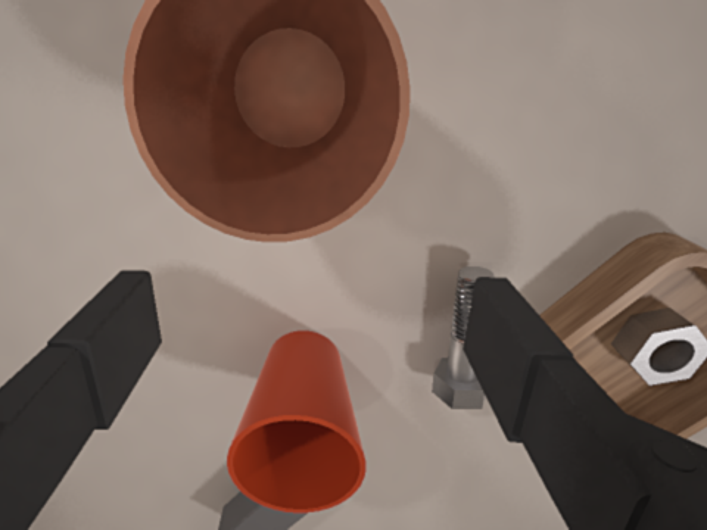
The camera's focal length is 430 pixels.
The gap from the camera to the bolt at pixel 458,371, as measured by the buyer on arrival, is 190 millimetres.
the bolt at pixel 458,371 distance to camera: 190 millimetres
